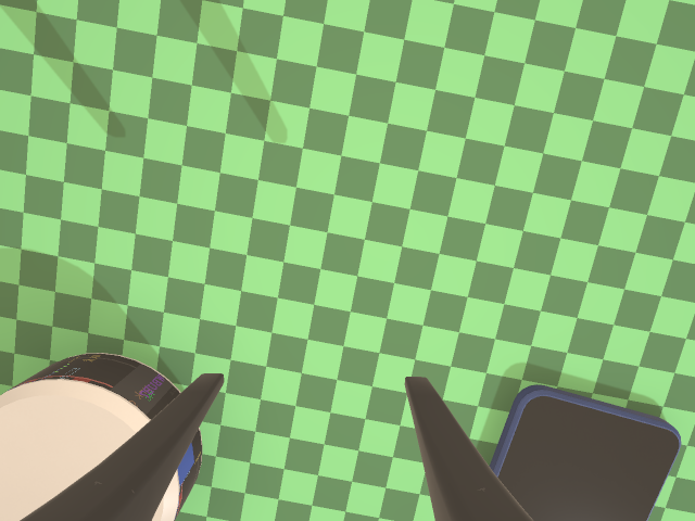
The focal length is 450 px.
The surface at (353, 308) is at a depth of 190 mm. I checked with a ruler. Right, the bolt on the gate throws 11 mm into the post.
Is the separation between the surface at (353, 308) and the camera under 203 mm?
yep

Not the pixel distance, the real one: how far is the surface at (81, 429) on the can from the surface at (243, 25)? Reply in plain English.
Straight-line distance, the surface at (81, 429) on the can to the surface at (243, 25): 163 mm.

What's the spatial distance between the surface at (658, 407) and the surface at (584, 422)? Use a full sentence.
Measured in 3D, the distance from the surface at (658, 407) to the surface at (584, 422) is 37 mm.

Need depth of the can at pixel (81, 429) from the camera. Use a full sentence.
The distance between the lens and the can at pixel (81, 429) is 164 mm.

